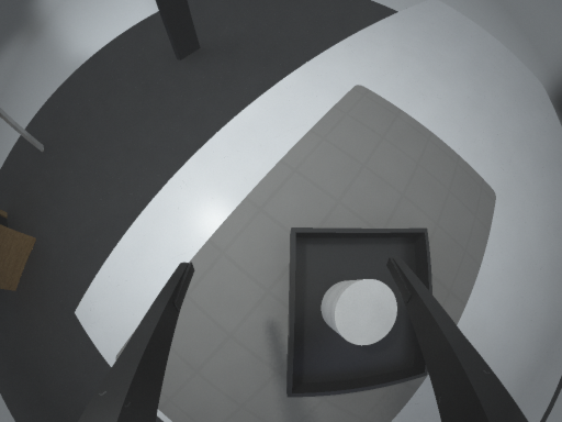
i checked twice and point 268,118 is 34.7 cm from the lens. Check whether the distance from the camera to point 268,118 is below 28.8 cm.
no

